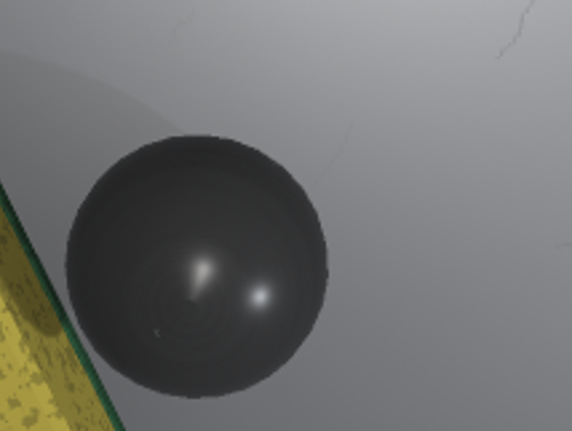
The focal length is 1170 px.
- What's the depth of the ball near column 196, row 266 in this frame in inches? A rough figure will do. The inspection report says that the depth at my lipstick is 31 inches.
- ~7 inches
